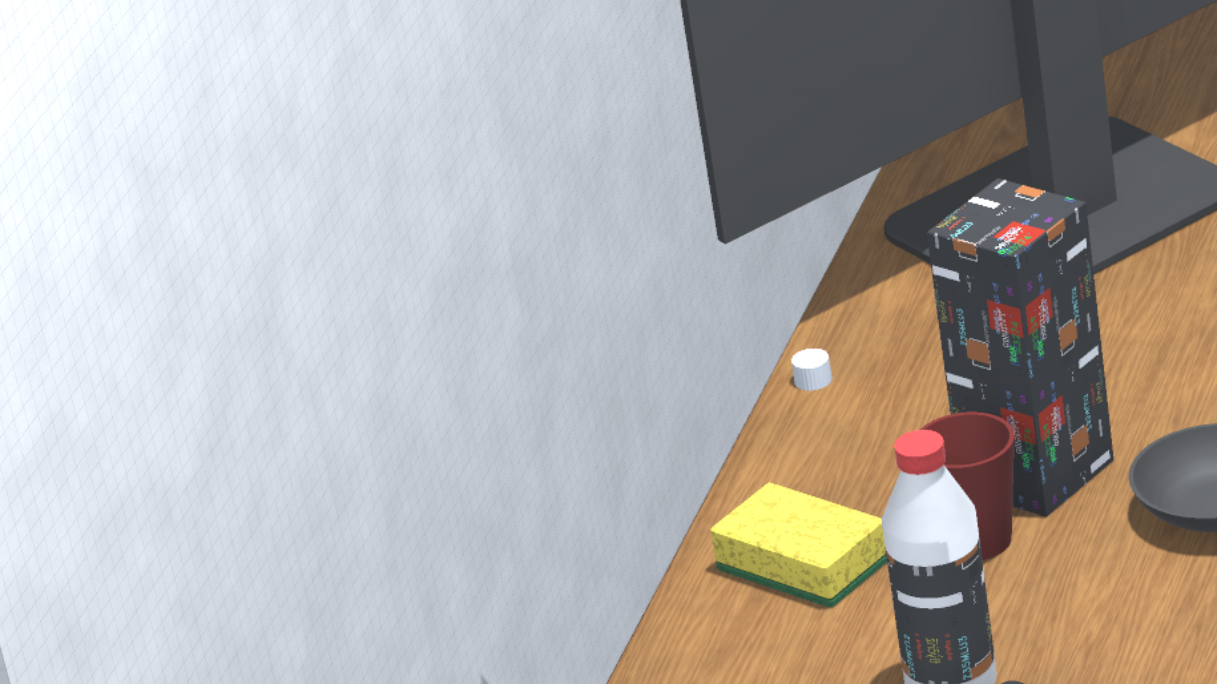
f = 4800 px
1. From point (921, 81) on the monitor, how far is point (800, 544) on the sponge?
about 0.41 m
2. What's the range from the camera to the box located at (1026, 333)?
about 3.07 m
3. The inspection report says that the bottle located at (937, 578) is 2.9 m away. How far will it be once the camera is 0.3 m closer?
2.6 m
